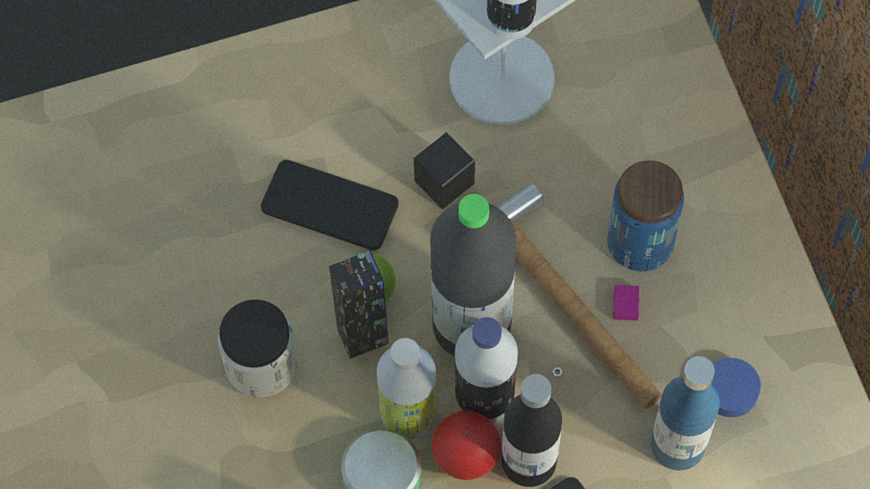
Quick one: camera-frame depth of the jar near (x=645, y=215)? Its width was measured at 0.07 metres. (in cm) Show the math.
True size ≈ 7.0 cm (as stated)
Edges: (611, 210), (679, 221)
Size in the image = sqrt((679 - 611)^2 + (221 - 210)^2) = 69 px
Focal length ≈ 2220 px
Depth = focal length * true size / size in the image = 2220 * 7.0 / 69 = 225.2 cm
